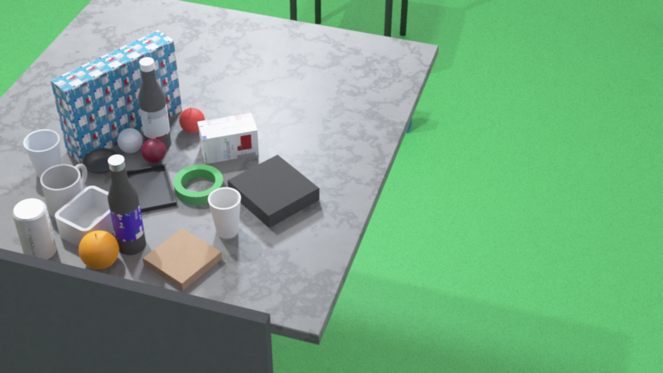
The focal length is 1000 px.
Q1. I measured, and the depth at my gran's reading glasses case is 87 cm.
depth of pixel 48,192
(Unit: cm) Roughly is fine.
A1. Looks like 208 cm.

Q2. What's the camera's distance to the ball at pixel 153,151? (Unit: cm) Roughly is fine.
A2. Maybe 223 cm.

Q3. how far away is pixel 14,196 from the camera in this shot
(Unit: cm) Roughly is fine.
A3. Looks like 218 cm.

